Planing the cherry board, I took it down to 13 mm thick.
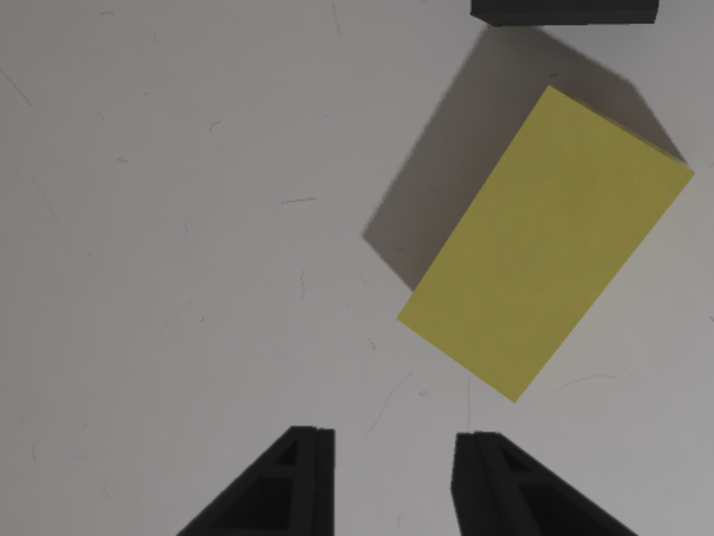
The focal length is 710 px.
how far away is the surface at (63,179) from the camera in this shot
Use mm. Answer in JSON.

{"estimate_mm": 330}

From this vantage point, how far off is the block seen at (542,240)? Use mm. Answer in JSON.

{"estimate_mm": 231}

